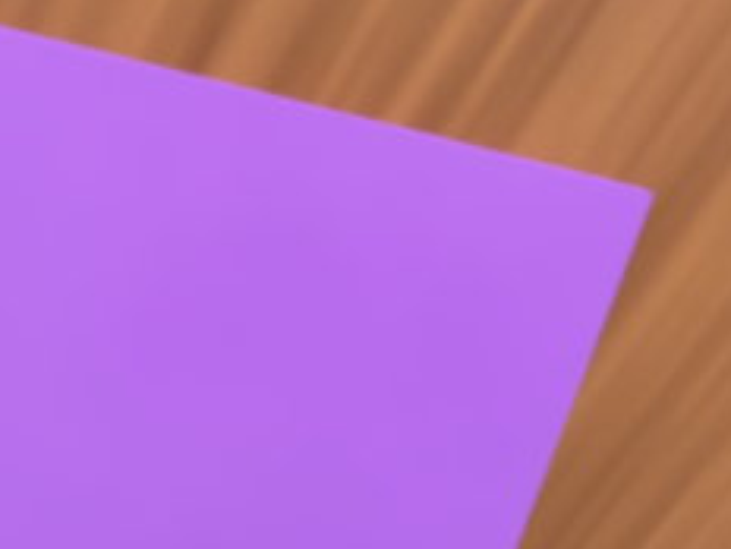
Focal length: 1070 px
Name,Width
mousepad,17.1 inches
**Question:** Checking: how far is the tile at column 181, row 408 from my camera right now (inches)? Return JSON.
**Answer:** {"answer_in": 5.2}

